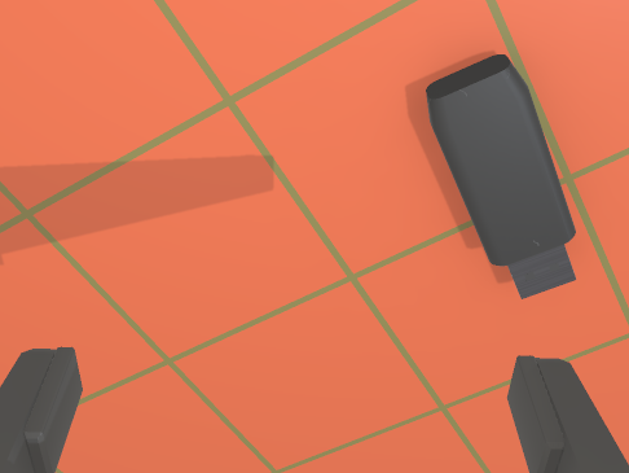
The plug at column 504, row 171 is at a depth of 13.9 cm.
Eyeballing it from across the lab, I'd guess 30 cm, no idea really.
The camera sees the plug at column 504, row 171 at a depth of 13.9 cm.
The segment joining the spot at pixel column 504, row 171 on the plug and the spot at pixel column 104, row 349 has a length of 9.9 cm.
